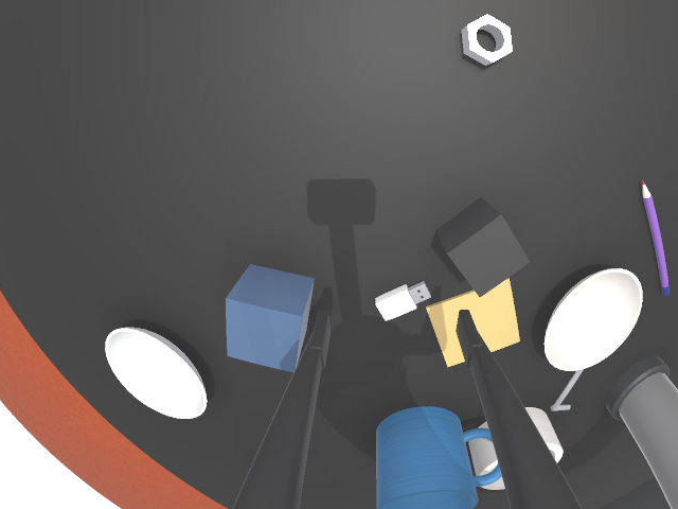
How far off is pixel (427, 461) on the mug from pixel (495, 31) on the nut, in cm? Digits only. 30.3
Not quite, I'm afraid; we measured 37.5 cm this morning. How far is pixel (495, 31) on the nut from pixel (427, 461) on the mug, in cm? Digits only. 37.5
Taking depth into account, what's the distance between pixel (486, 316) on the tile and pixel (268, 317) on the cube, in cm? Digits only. 19.2
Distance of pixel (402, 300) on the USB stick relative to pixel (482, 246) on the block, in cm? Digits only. 8.7
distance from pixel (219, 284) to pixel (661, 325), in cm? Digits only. 52.5
